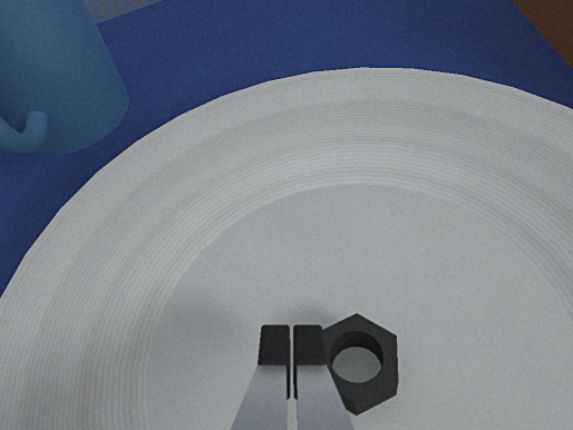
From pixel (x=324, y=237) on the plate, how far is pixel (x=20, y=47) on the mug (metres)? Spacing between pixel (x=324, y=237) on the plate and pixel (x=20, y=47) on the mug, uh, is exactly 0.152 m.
0.152 m

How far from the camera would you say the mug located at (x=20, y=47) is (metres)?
approximately 0.213 m

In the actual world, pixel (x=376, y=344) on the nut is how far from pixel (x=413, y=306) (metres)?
approximately 0.025 m

